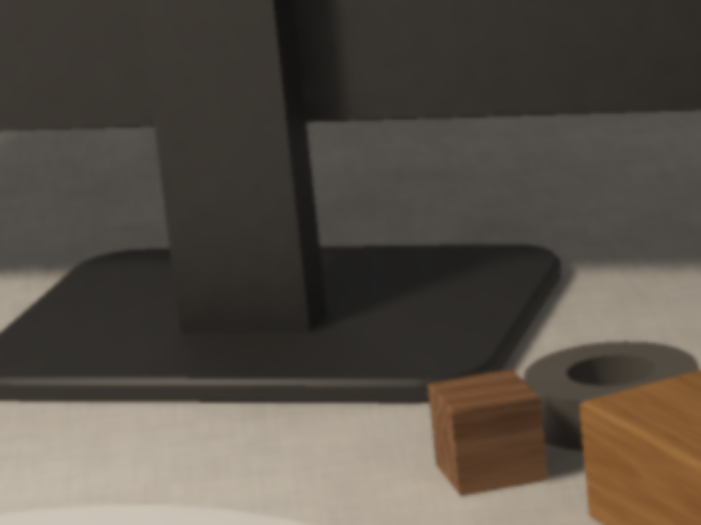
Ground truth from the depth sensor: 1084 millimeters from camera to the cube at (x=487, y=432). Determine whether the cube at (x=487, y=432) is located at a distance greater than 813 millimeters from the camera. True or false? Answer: true
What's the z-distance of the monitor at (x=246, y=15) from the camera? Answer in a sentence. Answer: Seen from the camera, the monitor at (x=246, y=15) lies at a depth of 1224 millimeters.
